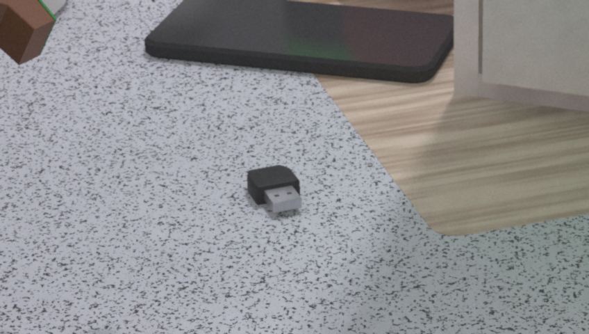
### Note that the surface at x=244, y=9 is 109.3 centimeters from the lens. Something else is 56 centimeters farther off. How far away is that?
165.3 centimeters

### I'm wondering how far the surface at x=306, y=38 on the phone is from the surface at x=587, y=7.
18.1 centimeters

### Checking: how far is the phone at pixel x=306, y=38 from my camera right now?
105 centimeters

